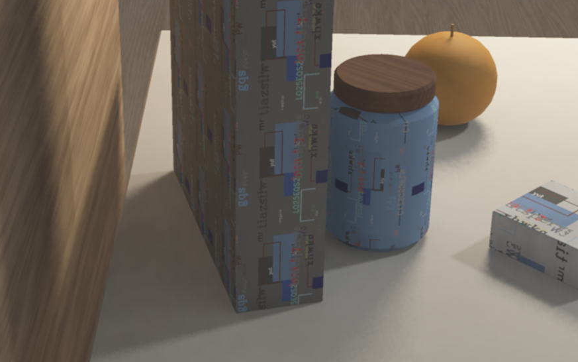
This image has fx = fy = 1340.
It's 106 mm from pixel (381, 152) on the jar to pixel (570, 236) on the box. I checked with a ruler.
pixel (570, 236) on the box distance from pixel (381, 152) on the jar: 106 mm
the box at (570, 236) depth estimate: 677 mm
